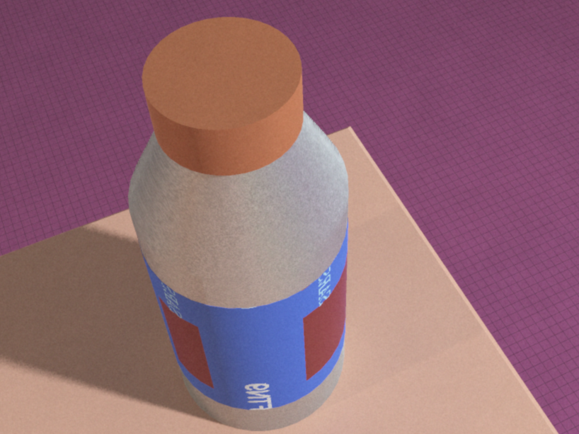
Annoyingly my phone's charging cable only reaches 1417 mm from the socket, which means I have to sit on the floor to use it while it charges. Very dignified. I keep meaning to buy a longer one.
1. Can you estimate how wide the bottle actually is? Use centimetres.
~4.6 cm.
